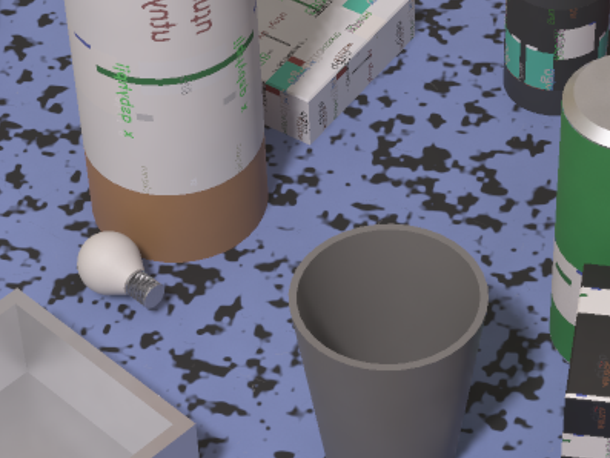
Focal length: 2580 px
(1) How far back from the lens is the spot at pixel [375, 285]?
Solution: about 0.99 meters
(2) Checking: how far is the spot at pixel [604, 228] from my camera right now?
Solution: about 0.97 meters
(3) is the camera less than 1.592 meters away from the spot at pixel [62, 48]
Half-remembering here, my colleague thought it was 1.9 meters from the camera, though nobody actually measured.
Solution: yes
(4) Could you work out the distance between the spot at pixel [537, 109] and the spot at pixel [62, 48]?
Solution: about 0.219 meters
